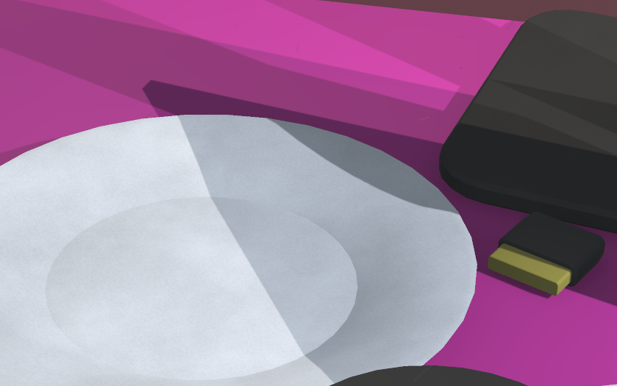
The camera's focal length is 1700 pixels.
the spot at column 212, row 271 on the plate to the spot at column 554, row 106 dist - 185mm
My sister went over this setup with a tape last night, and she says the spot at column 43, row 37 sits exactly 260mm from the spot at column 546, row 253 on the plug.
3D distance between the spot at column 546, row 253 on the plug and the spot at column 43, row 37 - 260mm
